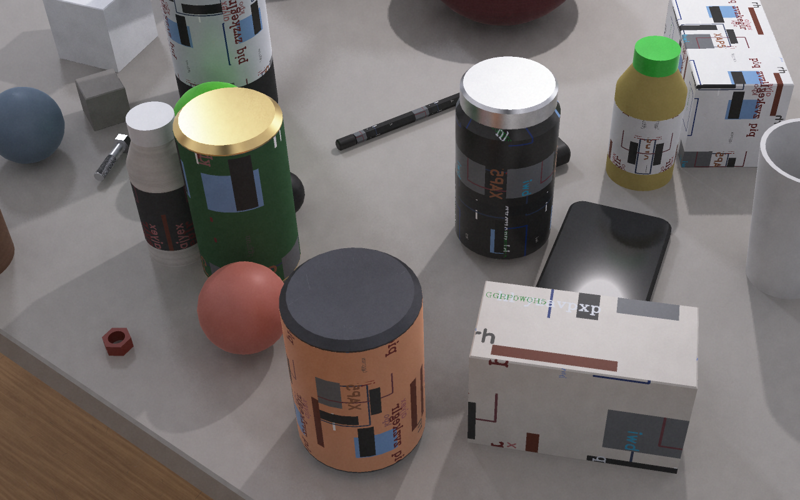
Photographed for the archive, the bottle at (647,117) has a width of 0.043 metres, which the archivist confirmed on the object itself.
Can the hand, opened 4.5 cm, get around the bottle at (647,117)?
Yes
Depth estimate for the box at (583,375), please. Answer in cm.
That's 51.9 cm.
